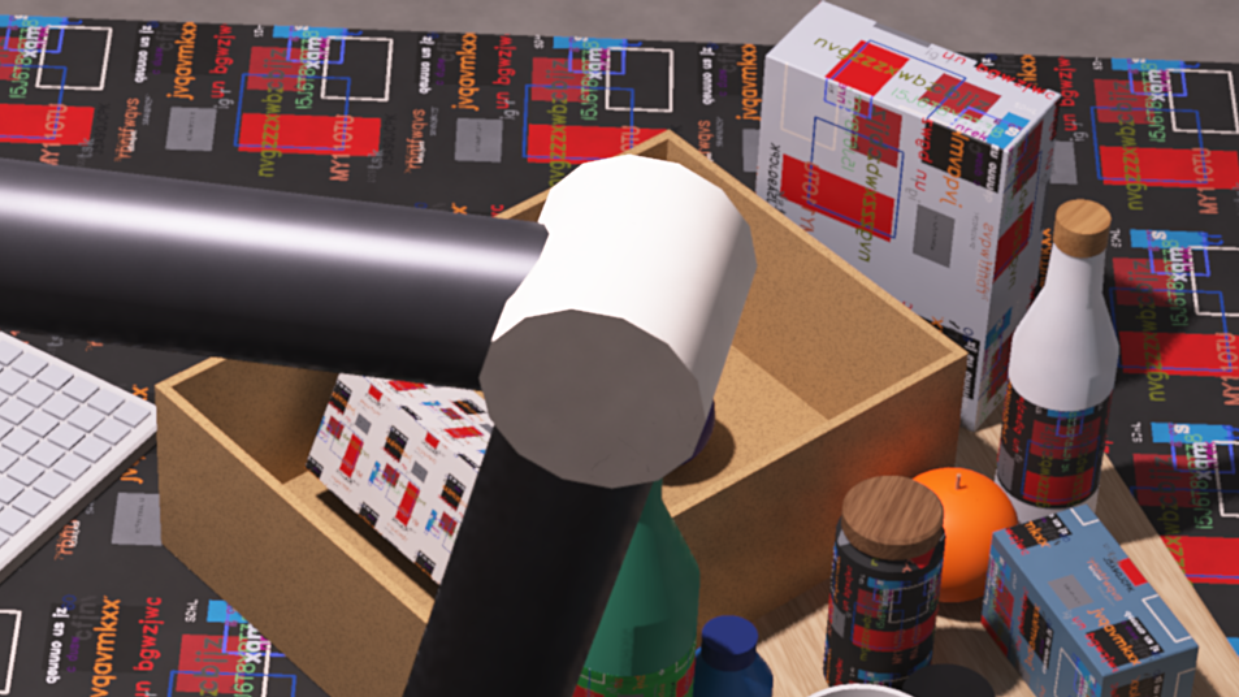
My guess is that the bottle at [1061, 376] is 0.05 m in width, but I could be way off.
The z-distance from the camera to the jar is 2.5 m.
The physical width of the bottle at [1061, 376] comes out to 0.06 m.
